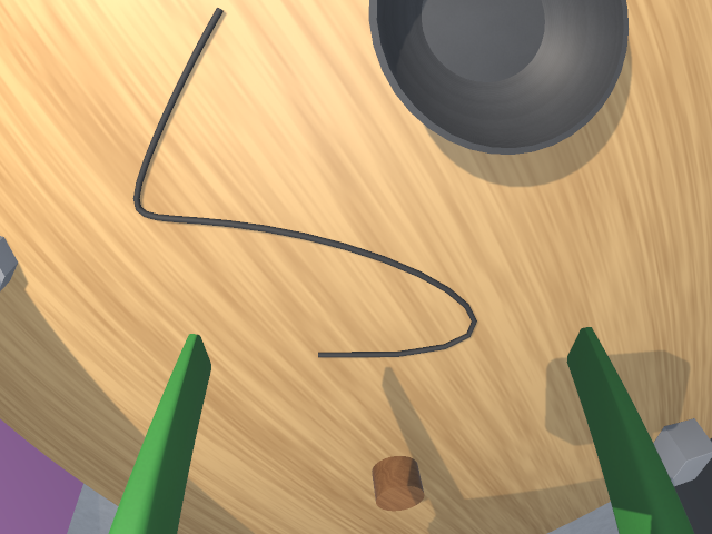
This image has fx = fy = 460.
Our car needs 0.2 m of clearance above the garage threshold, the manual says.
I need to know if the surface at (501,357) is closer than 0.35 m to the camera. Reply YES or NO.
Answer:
YES
